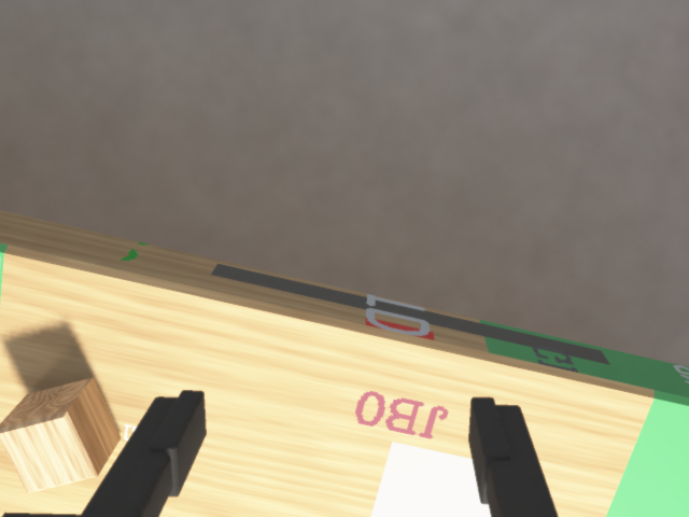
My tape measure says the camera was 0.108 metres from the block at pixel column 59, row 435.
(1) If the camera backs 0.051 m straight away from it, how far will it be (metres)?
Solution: 0.159 m
